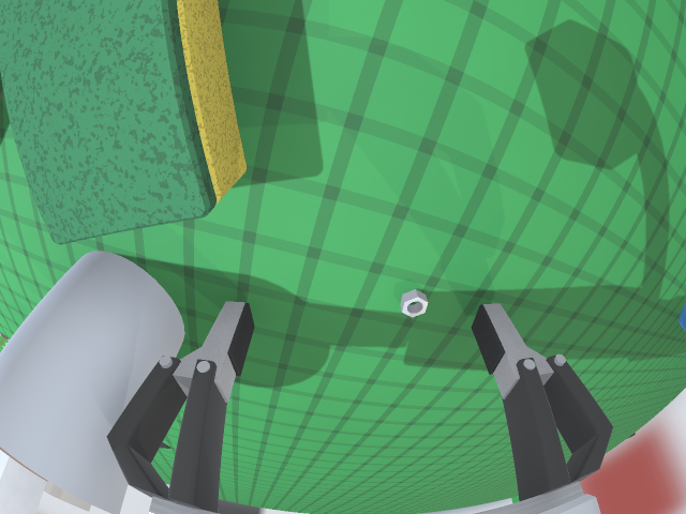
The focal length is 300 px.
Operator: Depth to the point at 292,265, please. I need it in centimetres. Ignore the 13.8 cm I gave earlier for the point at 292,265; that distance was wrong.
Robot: Roughly 11.1 cm.
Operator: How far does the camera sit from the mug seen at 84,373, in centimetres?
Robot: Around 6.8 cm.
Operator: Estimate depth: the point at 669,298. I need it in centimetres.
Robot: Its depth is about 13 cm.
